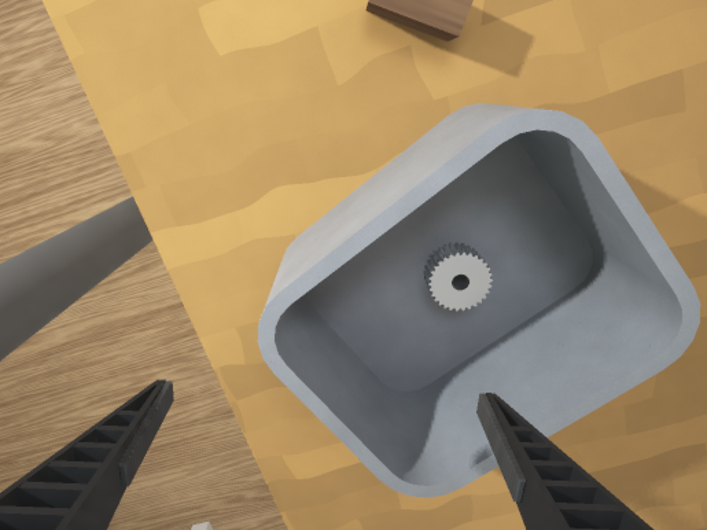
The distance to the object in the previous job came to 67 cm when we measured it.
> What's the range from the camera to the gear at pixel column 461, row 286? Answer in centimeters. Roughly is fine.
27
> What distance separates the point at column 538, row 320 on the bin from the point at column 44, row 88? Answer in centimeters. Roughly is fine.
110
